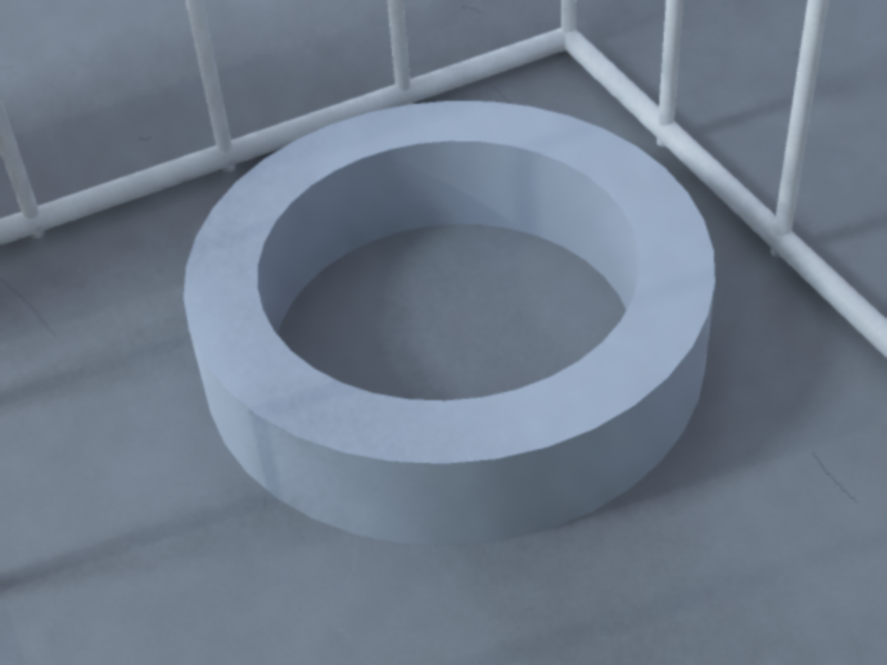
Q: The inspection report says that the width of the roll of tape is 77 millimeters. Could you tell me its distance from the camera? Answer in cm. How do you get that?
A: True size: about 7.7 cm (from the question)
Endpoints: (189, 323), (710, 323)
Apparent size = 710 - 189 = 521 px
Focal length: about 1410 px
Distance from the camera = focal length * true size / apparent size = 1410 * 7.7 / 521 = 20.8 cm
